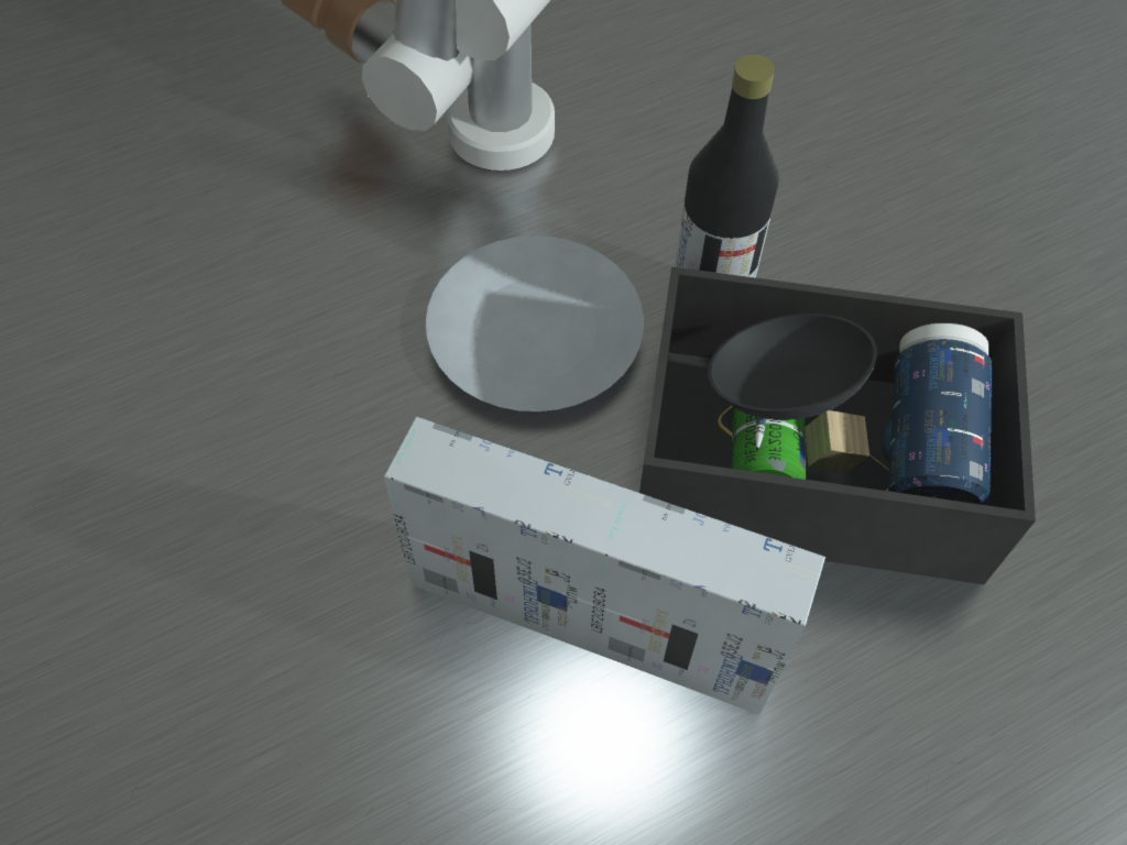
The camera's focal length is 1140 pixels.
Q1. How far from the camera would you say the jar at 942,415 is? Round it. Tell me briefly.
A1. 90cm or so.

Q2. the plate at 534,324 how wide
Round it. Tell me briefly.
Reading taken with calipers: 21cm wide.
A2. 21cm wide.

